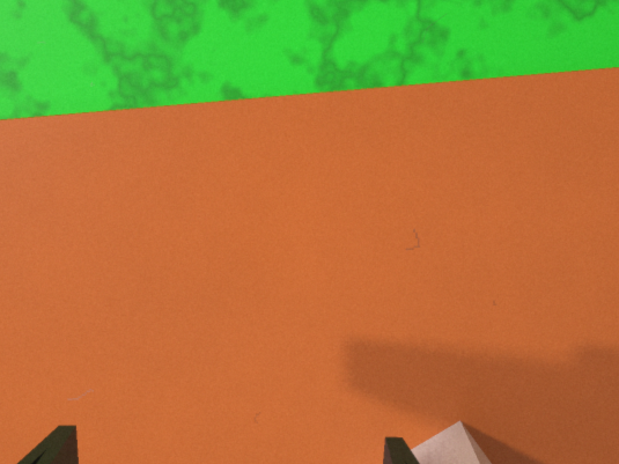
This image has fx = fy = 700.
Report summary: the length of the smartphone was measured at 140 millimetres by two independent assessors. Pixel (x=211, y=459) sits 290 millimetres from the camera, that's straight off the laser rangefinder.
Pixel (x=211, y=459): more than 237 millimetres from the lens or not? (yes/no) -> Yes
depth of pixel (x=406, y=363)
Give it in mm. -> The depth is 281 millimetres.
